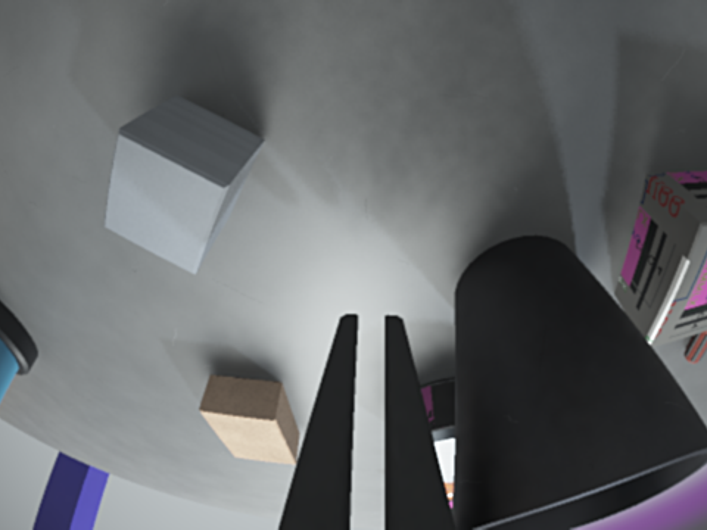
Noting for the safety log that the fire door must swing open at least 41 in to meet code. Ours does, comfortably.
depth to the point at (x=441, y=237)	5 in
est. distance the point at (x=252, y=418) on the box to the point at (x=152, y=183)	5 in
